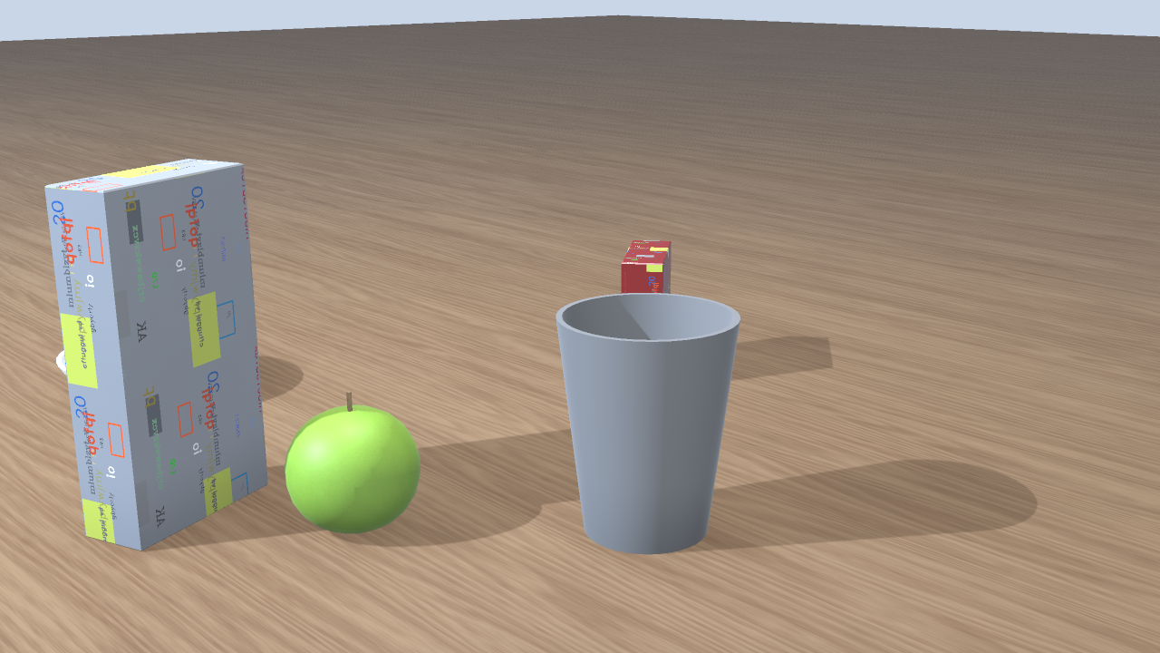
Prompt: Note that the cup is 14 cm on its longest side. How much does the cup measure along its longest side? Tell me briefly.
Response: The longest visible dimension of the cup is 14 cm.

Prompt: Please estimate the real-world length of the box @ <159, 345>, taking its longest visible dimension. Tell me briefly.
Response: The span of the box @ <159, 345> along its longest direction is 19 cm.

